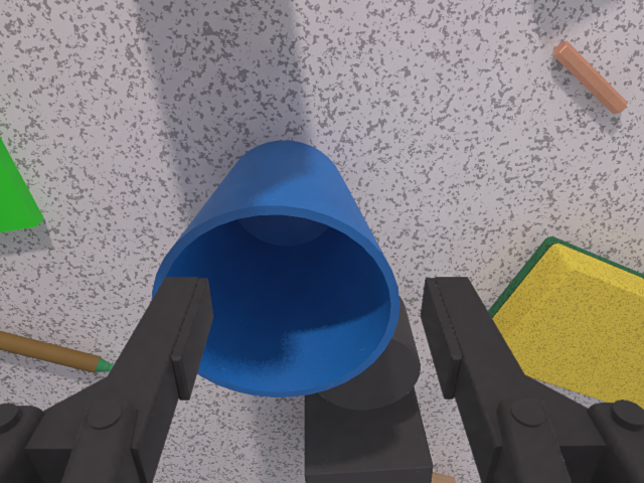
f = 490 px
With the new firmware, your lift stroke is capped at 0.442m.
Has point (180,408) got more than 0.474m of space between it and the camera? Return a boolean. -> false
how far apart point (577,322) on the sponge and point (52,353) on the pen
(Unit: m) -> 0.279m
